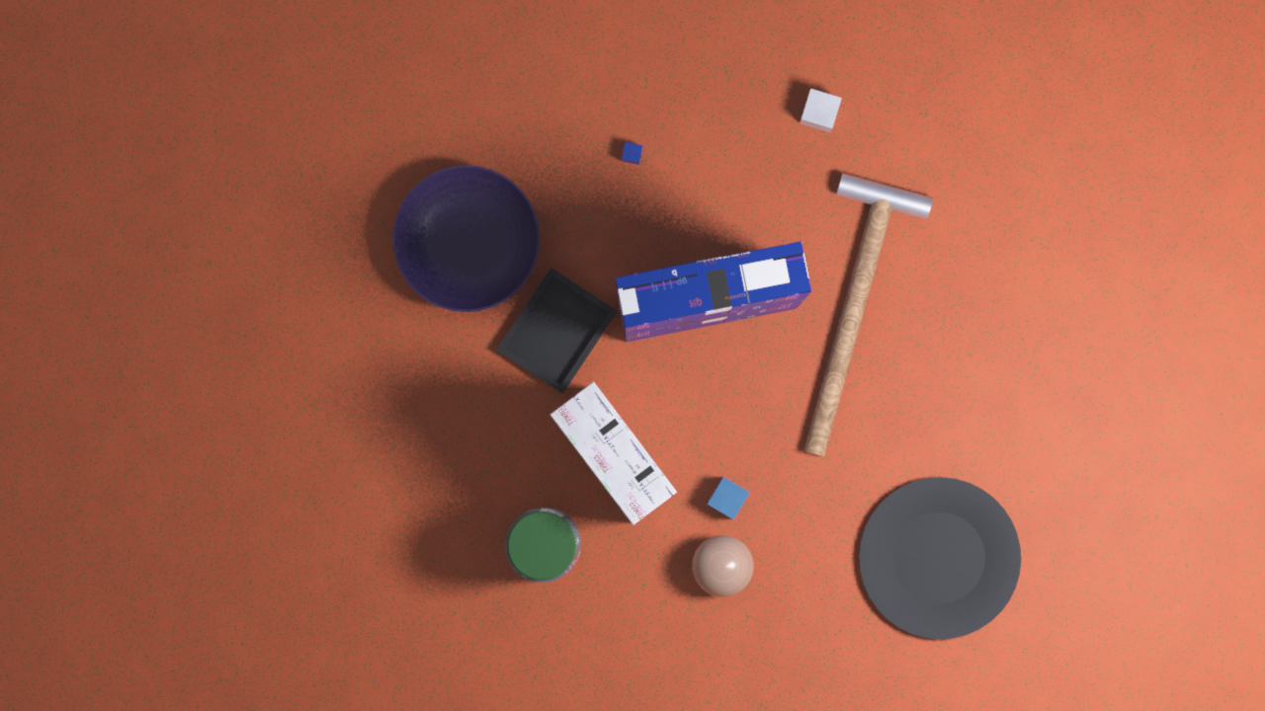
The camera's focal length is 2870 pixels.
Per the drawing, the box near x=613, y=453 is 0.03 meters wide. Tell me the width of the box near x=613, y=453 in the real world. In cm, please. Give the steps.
Actual size = 3.0 cm, as given
There's nothing to calculate: the width is 3.0 cm.
